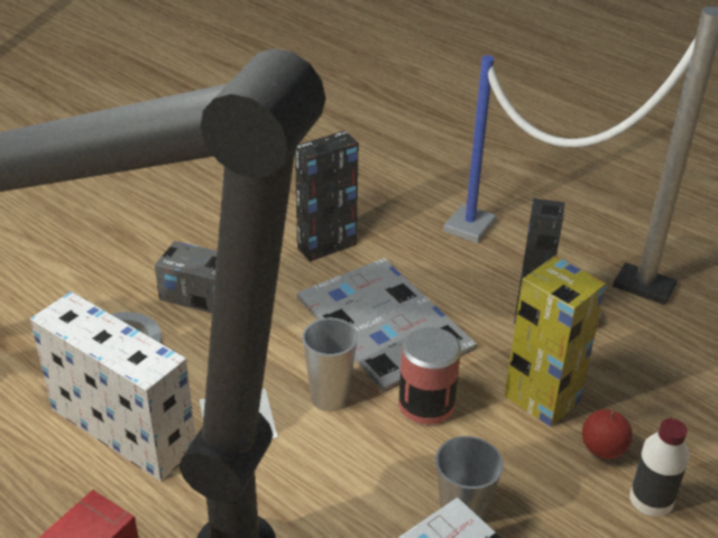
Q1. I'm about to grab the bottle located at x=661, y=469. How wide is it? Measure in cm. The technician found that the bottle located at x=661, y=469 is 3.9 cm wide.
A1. 3.9

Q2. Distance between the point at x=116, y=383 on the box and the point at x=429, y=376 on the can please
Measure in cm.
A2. 29.1

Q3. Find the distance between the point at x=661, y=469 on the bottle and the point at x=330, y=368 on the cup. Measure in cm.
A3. 31.8

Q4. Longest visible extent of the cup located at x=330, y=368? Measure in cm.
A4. 9.4

